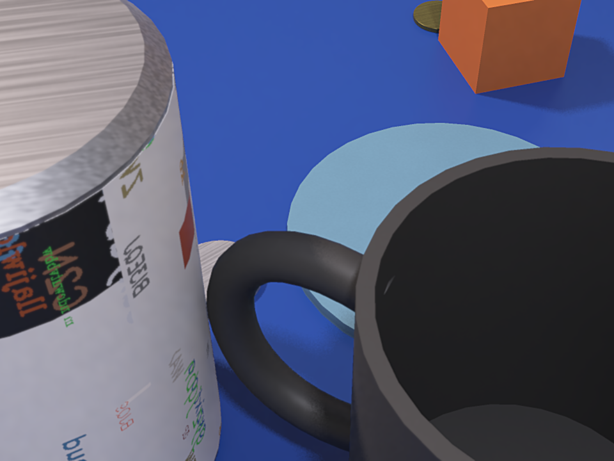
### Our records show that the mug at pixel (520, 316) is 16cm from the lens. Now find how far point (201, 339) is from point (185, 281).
1.7cm

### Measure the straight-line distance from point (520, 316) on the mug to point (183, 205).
6.5cm

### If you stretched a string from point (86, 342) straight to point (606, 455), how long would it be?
10.3cm

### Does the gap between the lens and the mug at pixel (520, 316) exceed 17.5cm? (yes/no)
No

